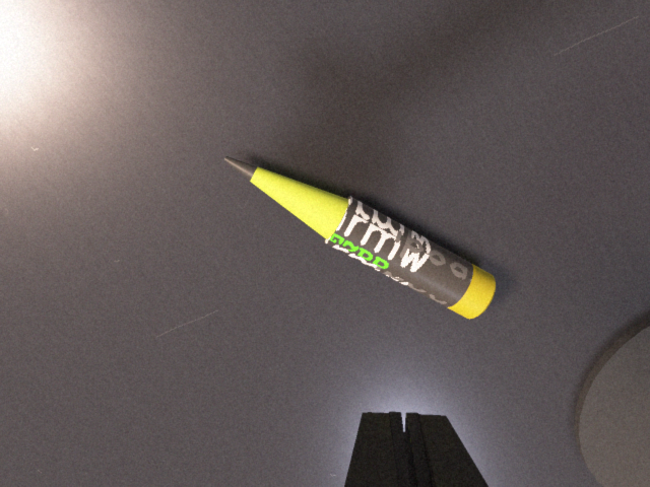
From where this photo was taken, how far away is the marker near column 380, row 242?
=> Around 16.5 centimeters
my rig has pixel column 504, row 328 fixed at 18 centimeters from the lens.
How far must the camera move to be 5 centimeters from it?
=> 13 centimeters
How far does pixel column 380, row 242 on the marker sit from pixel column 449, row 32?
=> Around 6.5 centimeters
